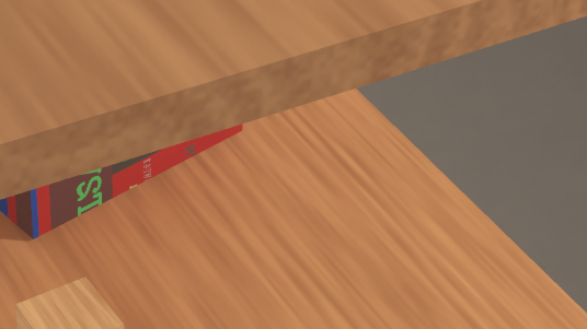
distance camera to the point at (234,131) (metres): 0.471
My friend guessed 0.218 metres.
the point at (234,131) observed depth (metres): 0.471
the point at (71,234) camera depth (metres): 0.434
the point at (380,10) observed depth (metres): 0.224
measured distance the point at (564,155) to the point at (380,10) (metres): 1.108
